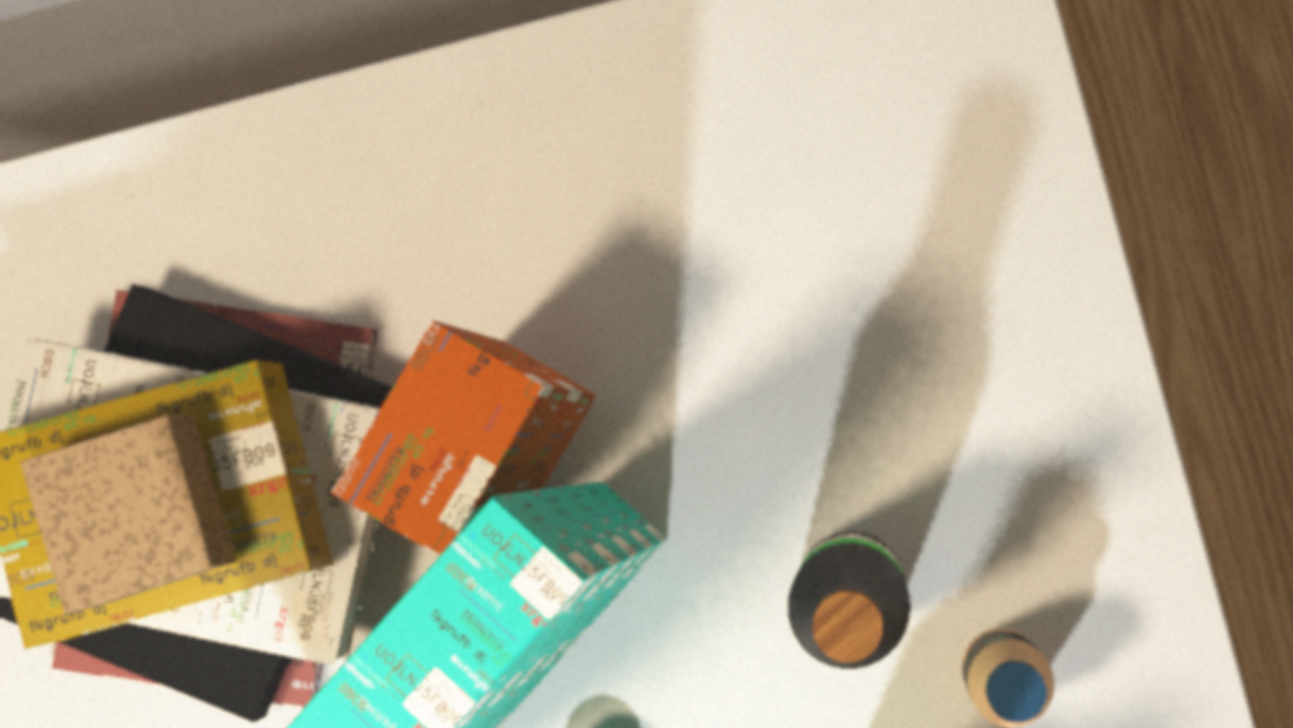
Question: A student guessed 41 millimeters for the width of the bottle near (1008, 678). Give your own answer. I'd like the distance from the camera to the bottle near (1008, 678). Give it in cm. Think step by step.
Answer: Actual size ≈ 4.3 cm
Edge pixels: (977, 707), (1036, 648)
Size in the image = √((1036 - 977)² + (707 - 648)²) = 83 px
Focal length ≈ 1760 px
Distance = focal length · actual size / size in the image = 1760 · 4.3 / 83 = 91.2 cm
